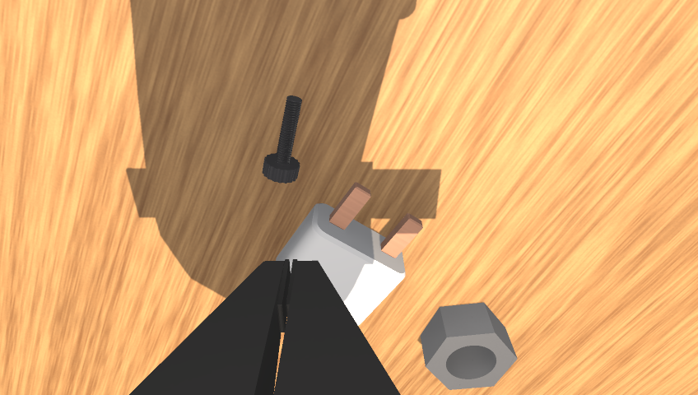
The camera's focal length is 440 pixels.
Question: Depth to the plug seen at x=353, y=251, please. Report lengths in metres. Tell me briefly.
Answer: The camera is 0.149 m from the plug seen at x=353, y=251.

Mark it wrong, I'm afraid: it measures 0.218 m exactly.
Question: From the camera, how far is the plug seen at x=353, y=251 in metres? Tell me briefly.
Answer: The camera is 0.218 m from the plug seen at x=353, y=251.

